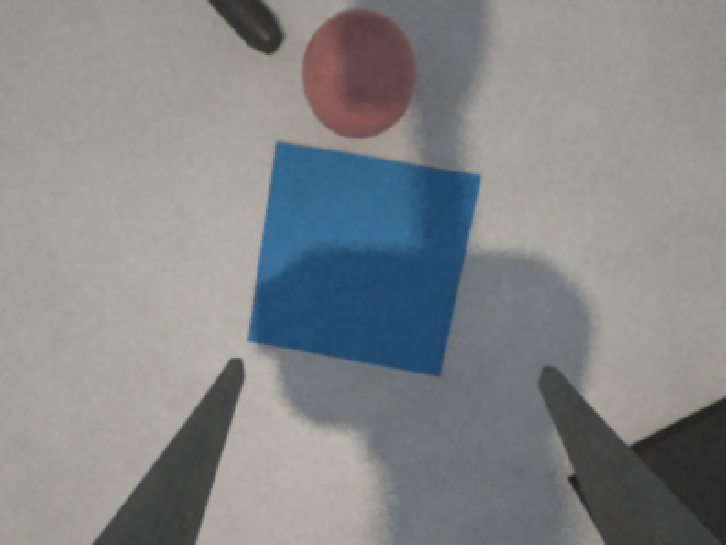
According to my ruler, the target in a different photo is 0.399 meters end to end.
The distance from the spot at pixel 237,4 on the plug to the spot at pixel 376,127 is 0.069 meters.
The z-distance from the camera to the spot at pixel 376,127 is 0.15 meters.
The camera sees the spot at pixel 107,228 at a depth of 0.179 meters.
